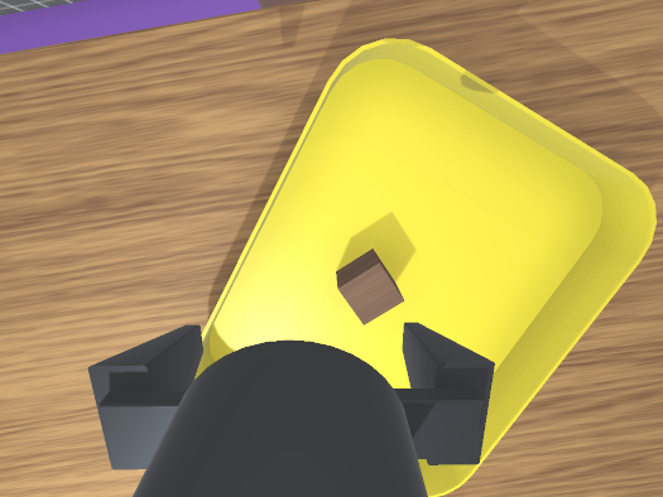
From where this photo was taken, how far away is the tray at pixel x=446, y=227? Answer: approximately 286 mm
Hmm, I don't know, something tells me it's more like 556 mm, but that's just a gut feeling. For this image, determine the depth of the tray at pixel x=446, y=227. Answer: approximately 286 mm
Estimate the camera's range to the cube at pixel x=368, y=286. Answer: approximately 262 mm
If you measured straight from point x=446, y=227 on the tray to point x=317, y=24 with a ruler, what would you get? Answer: approximately 171 mm
